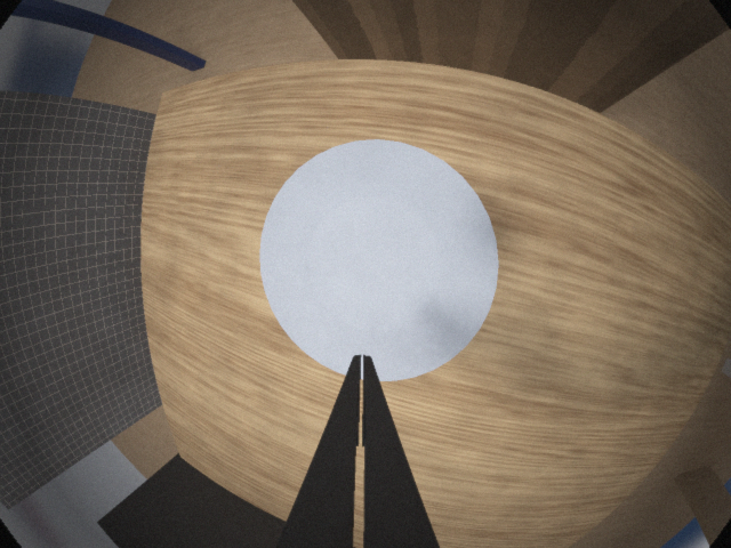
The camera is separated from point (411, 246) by 197 mm.
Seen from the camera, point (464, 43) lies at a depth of 469 mm.
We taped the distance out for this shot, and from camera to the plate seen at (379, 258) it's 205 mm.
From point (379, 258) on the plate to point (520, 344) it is 134 mm.
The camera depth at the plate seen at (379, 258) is 205 mm.
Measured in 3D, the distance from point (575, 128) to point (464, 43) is 556 mm.
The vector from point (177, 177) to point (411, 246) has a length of 274 mm.
